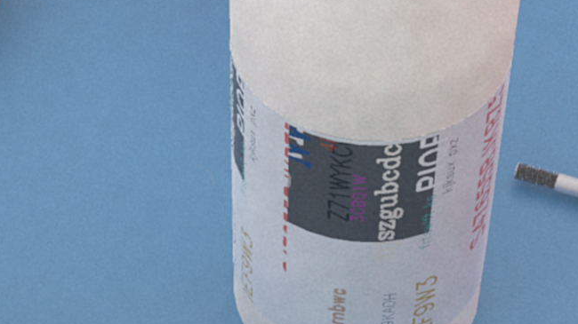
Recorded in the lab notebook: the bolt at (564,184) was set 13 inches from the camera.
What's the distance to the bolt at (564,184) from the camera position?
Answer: 13 inches.
